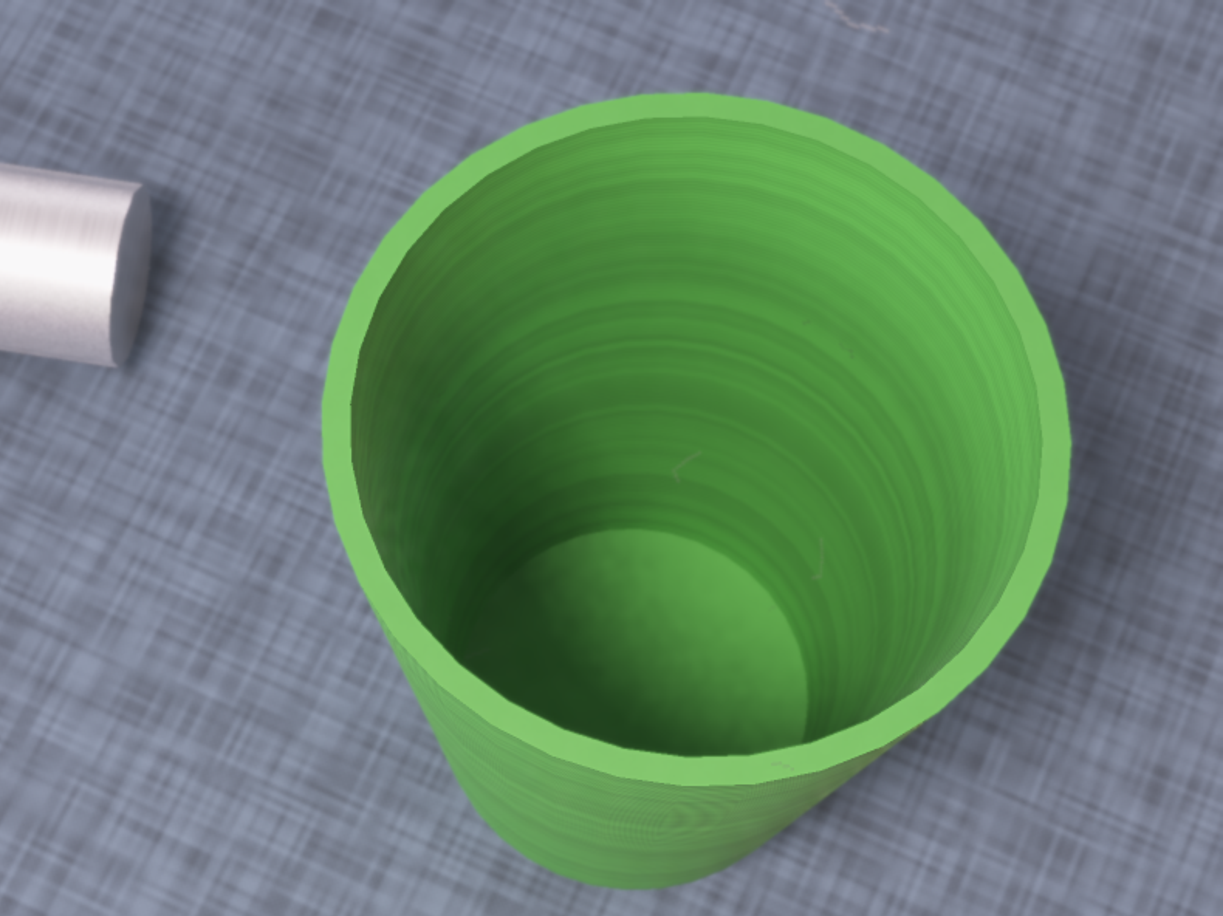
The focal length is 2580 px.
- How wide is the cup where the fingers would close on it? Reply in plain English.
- Around 0.079 m across.
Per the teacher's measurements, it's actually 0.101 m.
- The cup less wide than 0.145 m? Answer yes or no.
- Yes
